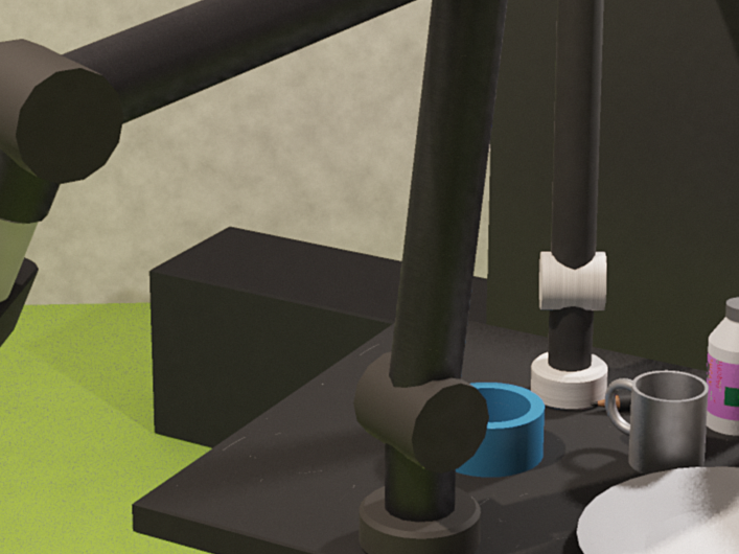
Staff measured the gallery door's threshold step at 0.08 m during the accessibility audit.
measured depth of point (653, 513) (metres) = 2
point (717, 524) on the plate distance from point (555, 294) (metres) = 0.3
